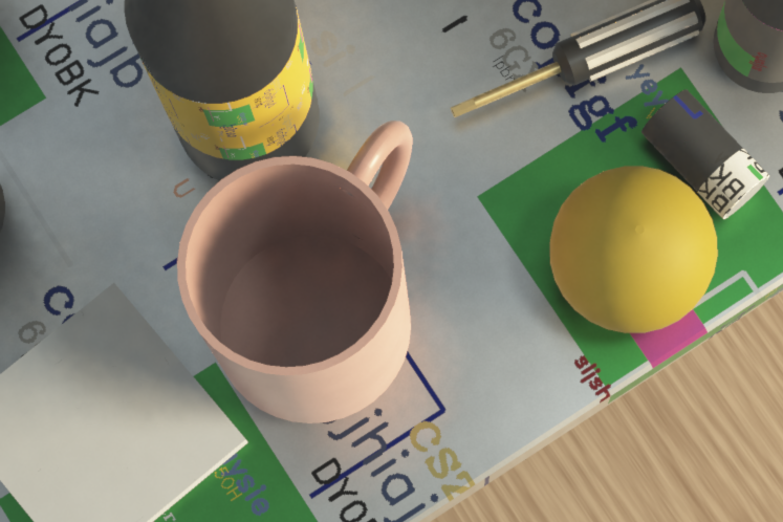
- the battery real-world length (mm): 52
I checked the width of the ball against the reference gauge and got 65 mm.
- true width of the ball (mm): 65
